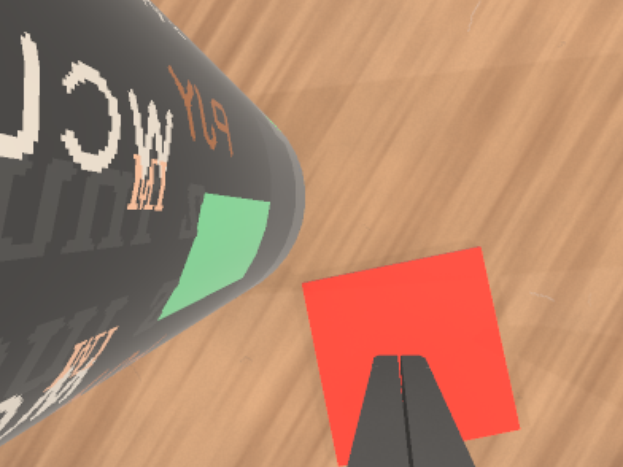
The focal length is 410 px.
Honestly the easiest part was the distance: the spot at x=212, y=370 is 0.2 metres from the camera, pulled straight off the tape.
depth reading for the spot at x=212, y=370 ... 0.2 metres
